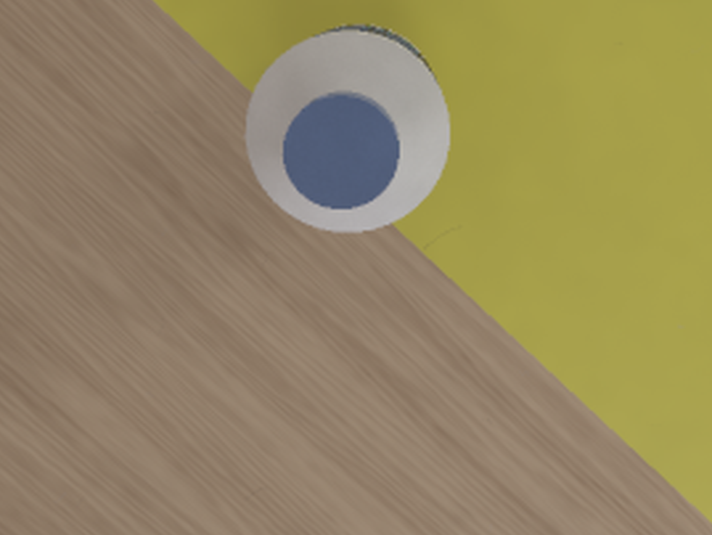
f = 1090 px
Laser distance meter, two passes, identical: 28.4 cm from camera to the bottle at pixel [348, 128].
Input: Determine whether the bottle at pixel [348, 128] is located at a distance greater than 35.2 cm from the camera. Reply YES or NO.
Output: NO
